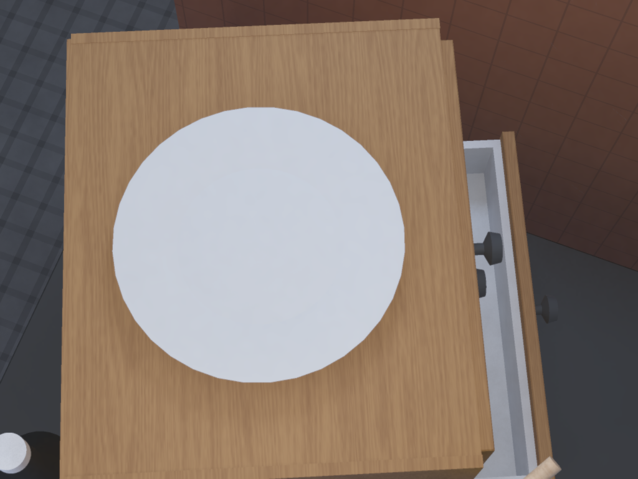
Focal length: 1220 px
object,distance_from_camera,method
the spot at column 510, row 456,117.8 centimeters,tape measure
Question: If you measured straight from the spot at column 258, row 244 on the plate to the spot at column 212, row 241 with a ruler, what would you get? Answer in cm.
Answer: 3.6

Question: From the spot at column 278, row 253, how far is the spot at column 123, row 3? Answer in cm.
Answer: 132.2

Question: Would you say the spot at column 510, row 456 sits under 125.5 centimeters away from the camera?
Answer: yes

